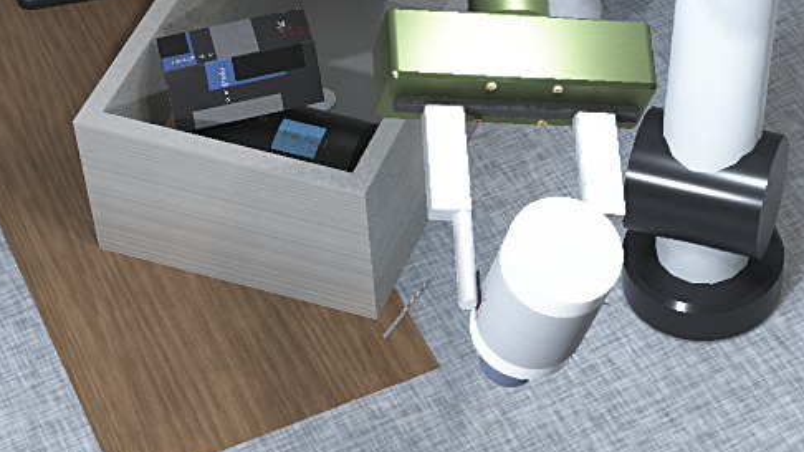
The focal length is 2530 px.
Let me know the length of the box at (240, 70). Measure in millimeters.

97 millimetres

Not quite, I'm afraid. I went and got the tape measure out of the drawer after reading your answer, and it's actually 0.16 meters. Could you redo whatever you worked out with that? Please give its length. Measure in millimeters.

160 millimetres

